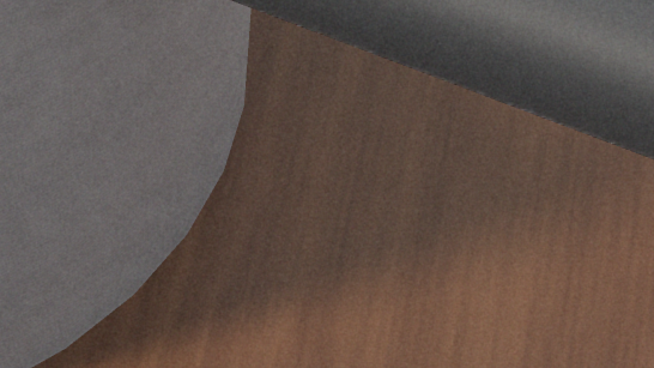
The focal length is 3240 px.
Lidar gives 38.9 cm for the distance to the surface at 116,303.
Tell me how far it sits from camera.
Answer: 38.9 cm
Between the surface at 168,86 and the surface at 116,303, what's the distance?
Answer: approx. 3.2 cm
